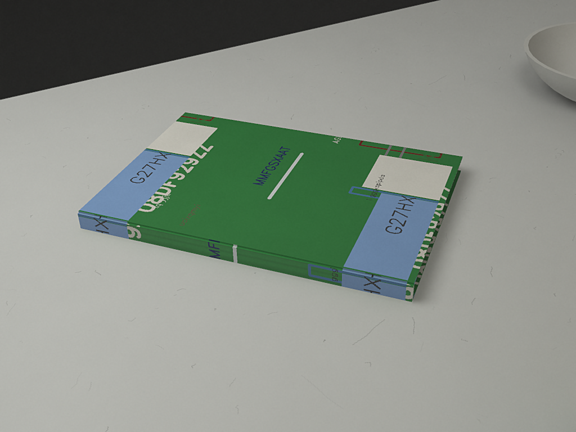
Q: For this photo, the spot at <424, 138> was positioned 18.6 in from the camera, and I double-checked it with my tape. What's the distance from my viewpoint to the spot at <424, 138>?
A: 18.6 in
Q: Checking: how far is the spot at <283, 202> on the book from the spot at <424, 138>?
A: 4.8 in
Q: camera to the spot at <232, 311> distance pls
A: 13.4 in
